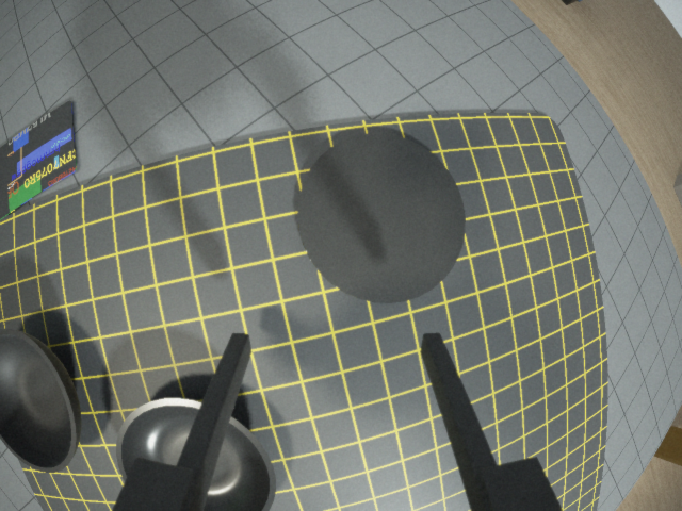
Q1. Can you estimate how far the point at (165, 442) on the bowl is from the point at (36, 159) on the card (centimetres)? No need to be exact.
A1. 18 cm

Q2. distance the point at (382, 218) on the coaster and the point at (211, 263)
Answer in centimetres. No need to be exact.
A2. 9 cm

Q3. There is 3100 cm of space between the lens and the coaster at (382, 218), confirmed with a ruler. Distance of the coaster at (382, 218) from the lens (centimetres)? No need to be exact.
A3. 3100 cm can't be right. It looks like about 16 cm.

